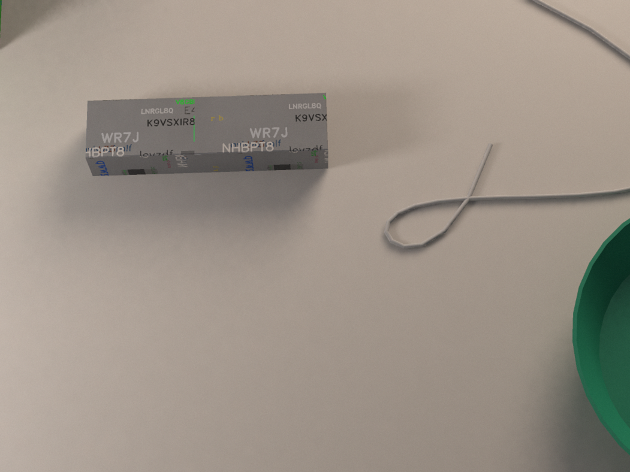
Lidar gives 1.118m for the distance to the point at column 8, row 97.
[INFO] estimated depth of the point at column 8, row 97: 1.118m.
